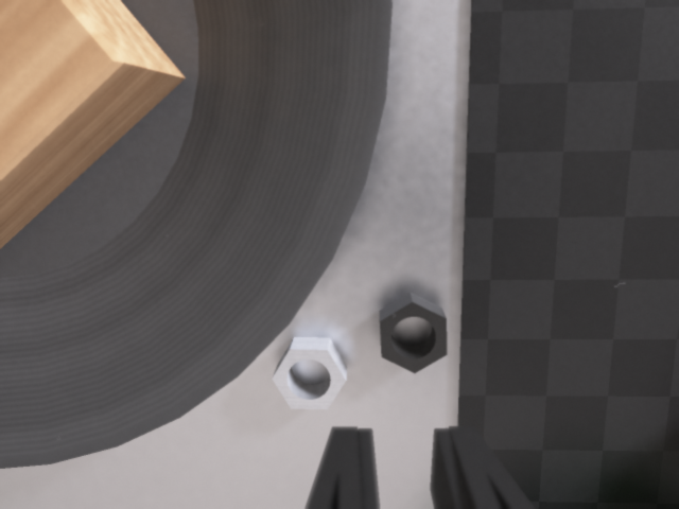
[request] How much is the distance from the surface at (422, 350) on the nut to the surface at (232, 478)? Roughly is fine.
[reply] Somewhere around 7 cm.
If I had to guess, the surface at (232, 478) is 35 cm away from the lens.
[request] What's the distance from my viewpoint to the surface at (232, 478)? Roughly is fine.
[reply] Approximately 16 cm.
